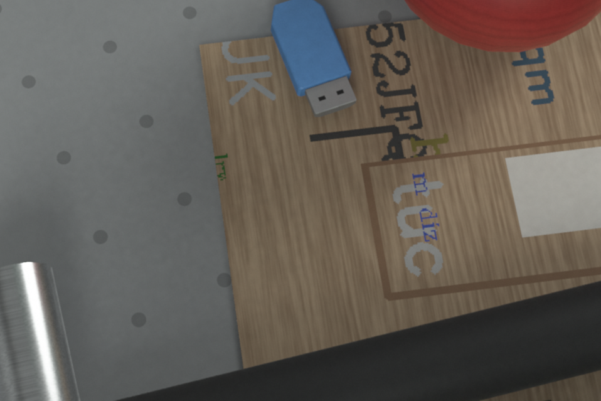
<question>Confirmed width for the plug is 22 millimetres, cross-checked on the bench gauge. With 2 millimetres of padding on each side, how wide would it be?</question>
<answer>26 millimetres</answer>
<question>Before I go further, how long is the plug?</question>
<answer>47 millimetres</answer>
